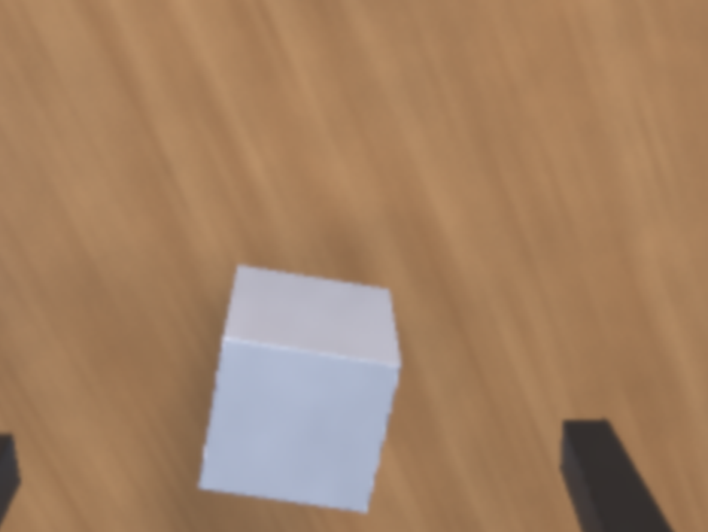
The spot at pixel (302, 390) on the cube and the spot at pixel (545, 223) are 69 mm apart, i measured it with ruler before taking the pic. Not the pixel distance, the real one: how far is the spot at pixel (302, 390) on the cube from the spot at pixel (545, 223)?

69 mm.

